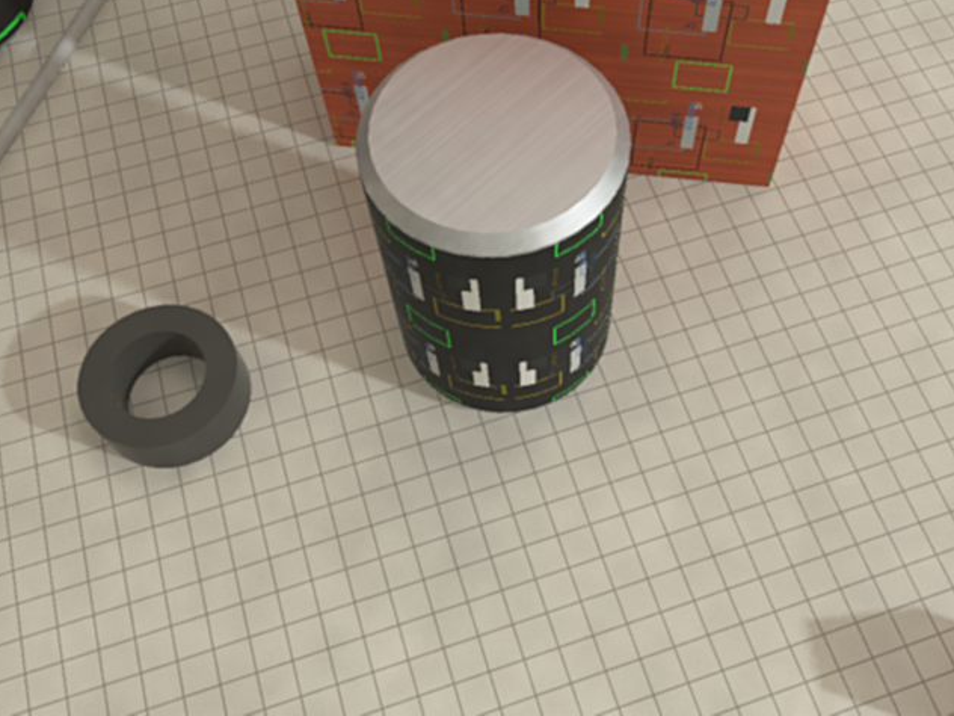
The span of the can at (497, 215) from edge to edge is 70mm.
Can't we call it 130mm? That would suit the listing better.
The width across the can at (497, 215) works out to 70mm.
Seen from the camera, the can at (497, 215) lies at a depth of 267mm.
